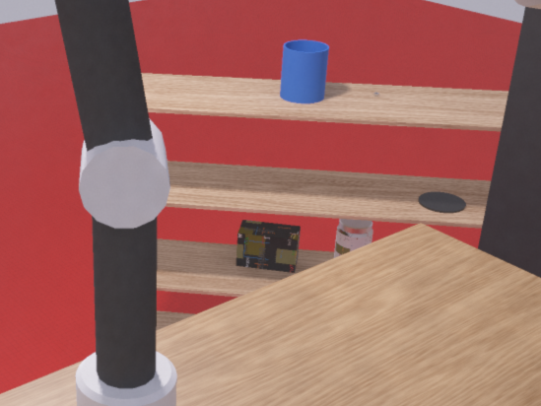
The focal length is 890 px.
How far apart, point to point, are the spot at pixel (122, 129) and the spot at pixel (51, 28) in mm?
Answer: I'd say 4739 mm.
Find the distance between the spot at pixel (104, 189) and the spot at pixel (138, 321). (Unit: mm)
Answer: About 106 mm, straight-line.
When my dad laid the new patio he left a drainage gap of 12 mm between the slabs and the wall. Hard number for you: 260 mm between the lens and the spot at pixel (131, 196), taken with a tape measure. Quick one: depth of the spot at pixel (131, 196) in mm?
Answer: 260 mm, going by the figure you gave.
